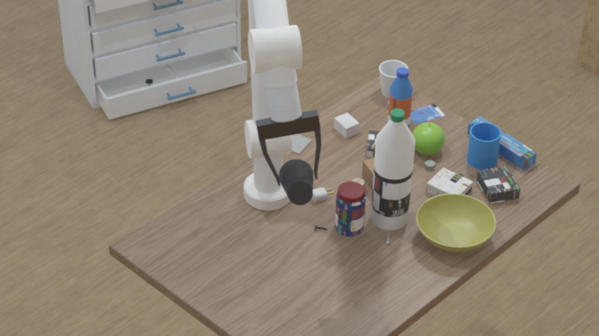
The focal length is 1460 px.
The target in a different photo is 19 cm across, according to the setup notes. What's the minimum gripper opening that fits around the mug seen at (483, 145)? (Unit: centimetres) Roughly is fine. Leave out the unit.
7
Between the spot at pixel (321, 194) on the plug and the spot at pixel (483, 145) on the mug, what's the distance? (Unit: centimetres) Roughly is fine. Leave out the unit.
41
